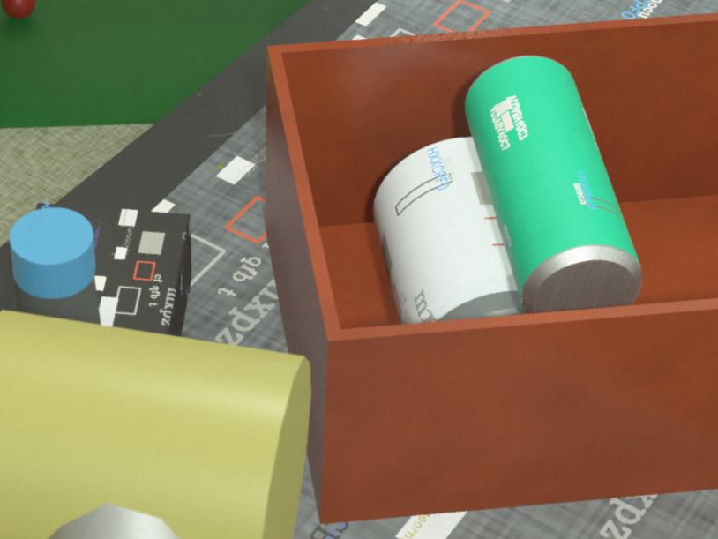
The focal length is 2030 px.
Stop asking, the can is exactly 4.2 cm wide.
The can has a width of 4.2 cm.
